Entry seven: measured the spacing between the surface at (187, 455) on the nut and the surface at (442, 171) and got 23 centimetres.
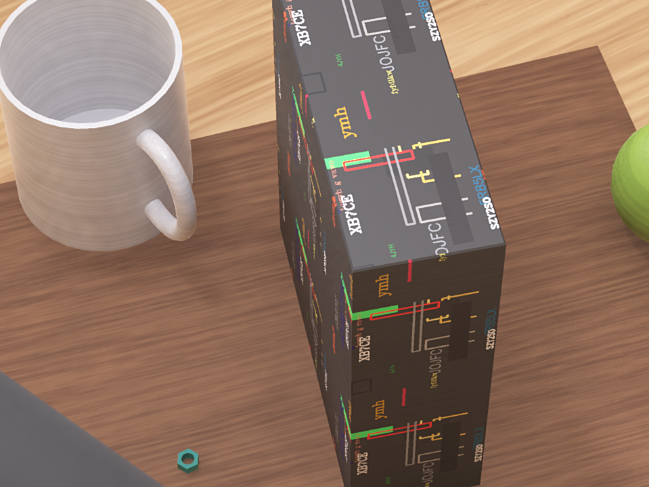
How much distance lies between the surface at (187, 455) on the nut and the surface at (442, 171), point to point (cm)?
Measured in 3D, the distance from the surface at (187, 455) on the nut to the surface at (442, 171) is 23 centimetres.
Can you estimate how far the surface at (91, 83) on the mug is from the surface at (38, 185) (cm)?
From the surface at (91, 83) on the mug to the surface at (38, 185) it is 8.2 centimetres.
